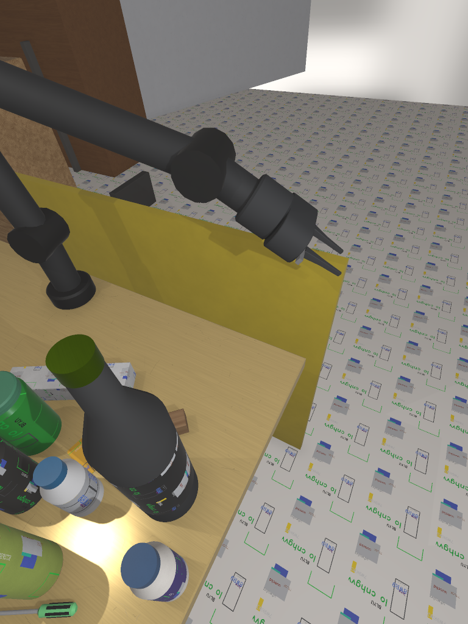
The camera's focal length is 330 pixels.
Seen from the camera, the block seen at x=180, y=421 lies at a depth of 18.1 in.
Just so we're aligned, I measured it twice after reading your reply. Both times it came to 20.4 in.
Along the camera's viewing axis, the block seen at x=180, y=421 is 20.4 in out.
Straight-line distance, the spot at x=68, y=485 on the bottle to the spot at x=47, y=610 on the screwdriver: 5.5 in.
